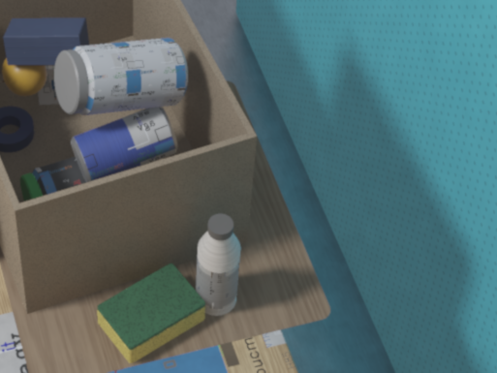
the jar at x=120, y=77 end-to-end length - 16 cm
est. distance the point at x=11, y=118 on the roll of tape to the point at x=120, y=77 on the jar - 30 cm
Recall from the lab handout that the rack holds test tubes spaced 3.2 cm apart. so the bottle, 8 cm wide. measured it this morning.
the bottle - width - 8 cm
